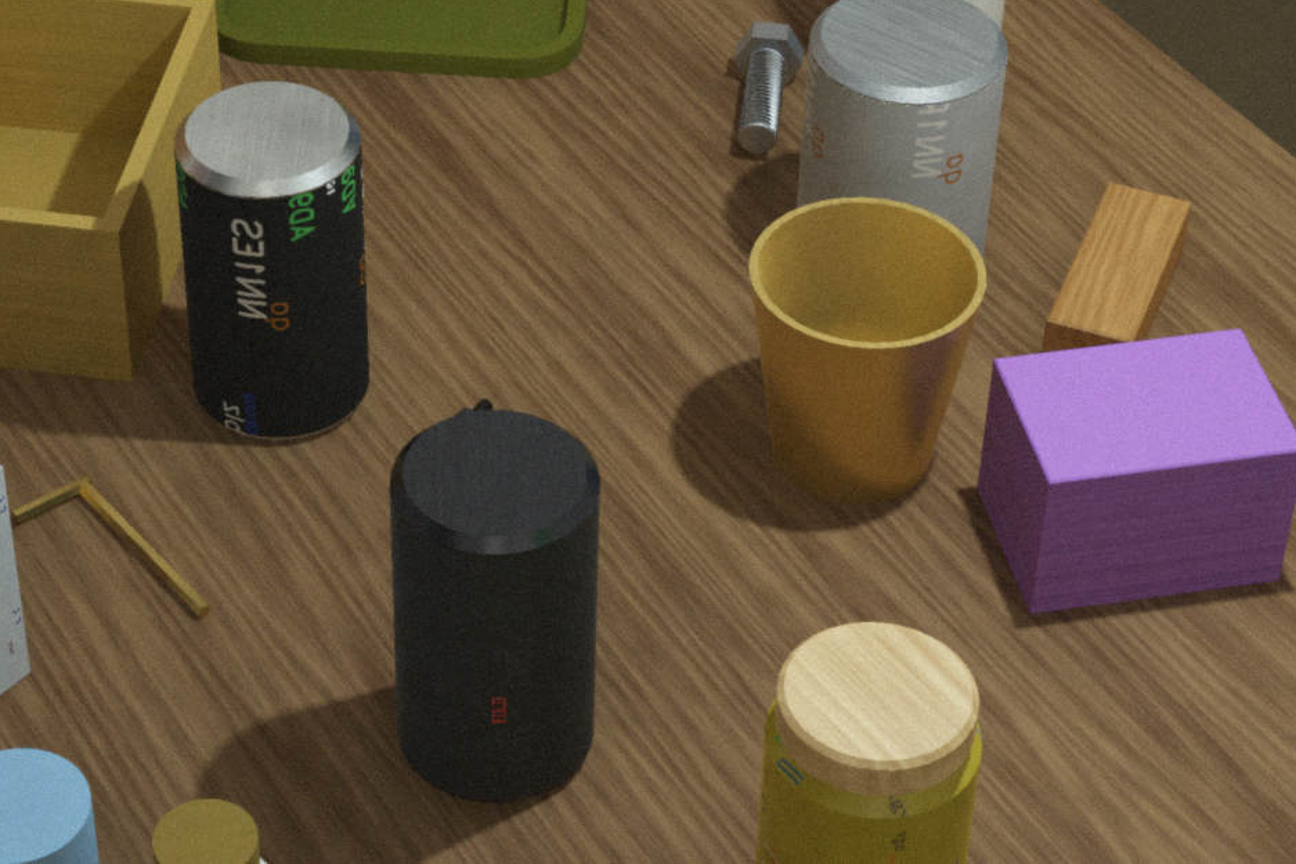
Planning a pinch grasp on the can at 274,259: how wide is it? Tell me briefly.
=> The can at 274,259: about 6.4 cm.
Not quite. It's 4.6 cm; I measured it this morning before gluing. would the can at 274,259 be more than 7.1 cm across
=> no
